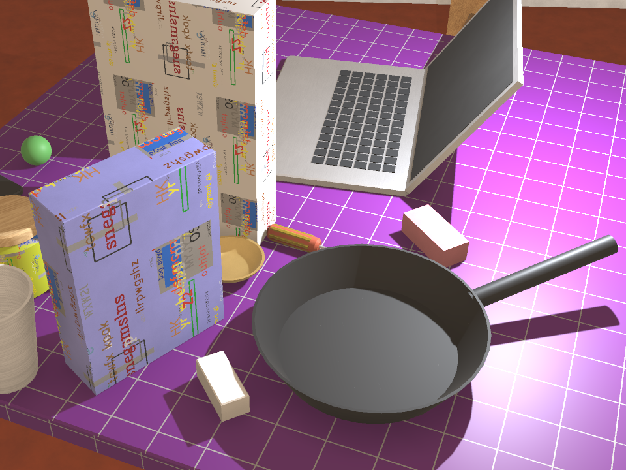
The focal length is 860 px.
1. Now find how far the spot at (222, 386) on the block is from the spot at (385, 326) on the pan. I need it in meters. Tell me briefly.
About 0.198 m.
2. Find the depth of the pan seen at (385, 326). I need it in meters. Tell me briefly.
Close to 0.922 m.
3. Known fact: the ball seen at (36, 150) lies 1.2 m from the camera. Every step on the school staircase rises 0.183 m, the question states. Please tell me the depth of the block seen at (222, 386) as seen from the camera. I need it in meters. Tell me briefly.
The camera is 0.881 m from the block seen at (222, 386).
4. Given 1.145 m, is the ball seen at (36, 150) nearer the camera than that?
no
